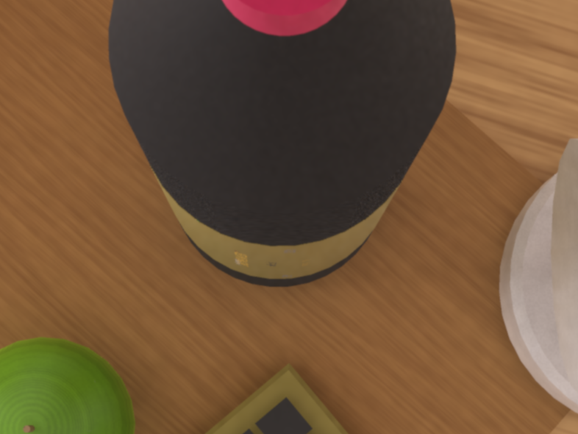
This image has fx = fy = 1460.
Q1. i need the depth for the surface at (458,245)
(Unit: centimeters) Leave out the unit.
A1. 59.6

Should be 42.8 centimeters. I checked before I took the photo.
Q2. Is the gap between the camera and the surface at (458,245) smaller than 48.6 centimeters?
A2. yes

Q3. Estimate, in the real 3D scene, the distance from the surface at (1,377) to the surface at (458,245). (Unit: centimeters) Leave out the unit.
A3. 13.8

